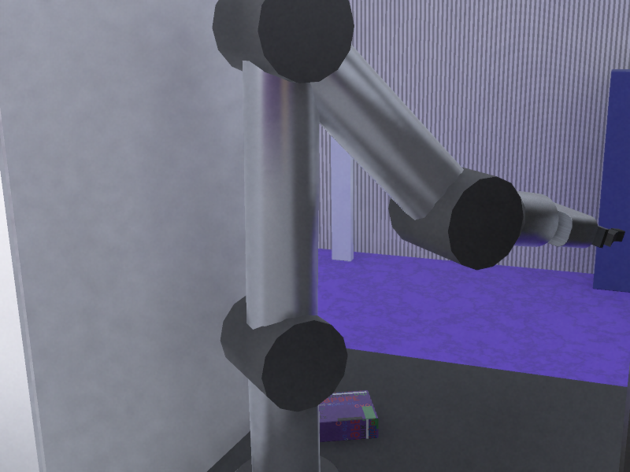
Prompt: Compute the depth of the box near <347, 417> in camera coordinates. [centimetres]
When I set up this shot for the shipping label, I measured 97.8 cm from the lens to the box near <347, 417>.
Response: 97.8 cm

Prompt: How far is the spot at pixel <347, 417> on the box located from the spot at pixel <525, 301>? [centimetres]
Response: ~288.5 cm

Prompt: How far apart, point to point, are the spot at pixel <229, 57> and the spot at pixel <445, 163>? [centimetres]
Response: ~22.2 cm

